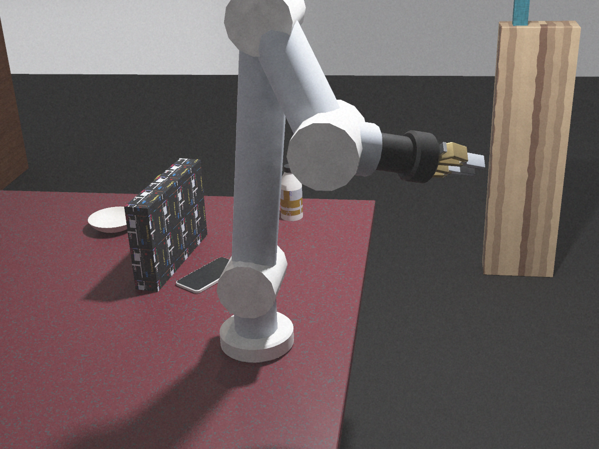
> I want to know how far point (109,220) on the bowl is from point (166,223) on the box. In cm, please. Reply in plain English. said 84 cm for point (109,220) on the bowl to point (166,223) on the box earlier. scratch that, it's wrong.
Taking depth into account, point (109,220) on the bowl and point (166,223) on the box are 37.4 cm apart.
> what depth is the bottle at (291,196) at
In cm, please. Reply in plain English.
The camera sees the bottle at (291,196) at a depth of 201 cm.
